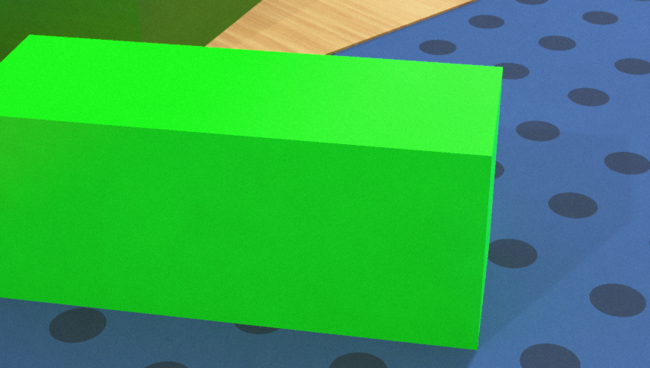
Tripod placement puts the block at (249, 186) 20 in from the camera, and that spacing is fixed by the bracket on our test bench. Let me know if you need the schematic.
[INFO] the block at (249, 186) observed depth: 20 in.
